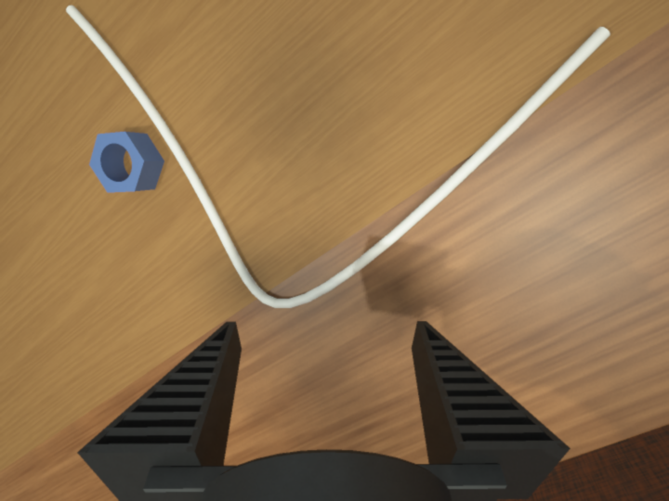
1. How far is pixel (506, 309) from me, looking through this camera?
Depth: 198 mm.
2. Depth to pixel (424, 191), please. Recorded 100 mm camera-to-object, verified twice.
100 mm, as you mentioned.
